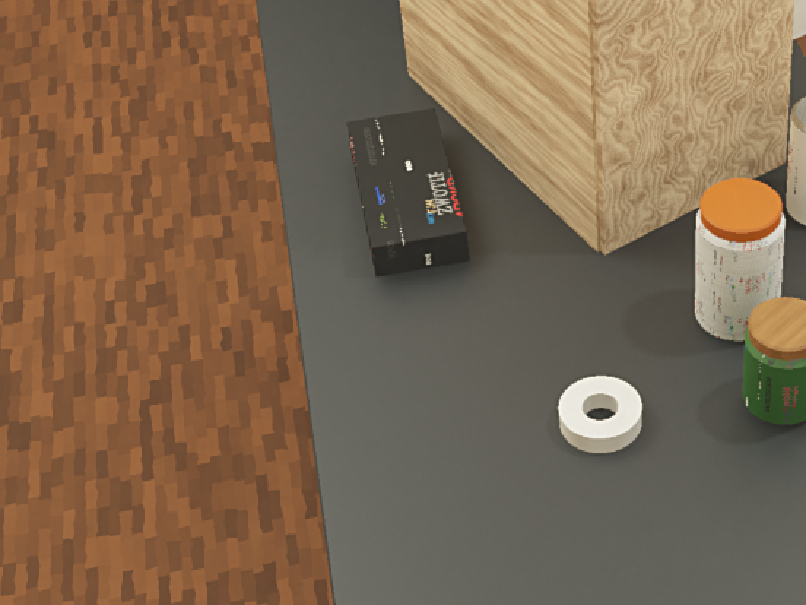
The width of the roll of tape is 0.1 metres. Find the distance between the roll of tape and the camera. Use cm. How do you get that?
Actual span = 10.0 cm (as stated)
Edge pixels: (559, 415), (641, 415)
Apparent span = 641 - 559 = 82 px
Focal length ≈ 1800 px
Depth = focal length · actual span / apparent span = 1800 · 10.0 / 82 = 219.5 cm
